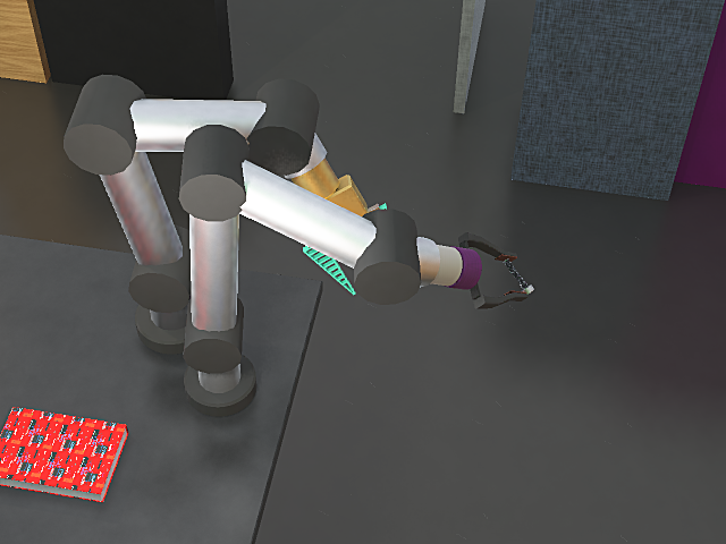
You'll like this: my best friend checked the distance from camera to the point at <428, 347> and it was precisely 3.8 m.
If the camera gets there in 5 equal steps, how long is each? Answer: It works out to 0.76 m.
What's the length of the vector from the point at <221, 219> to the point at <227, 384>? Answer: The straight-line distance between the point at <221, 219> and the point at <227, 384> is 0.5 m.
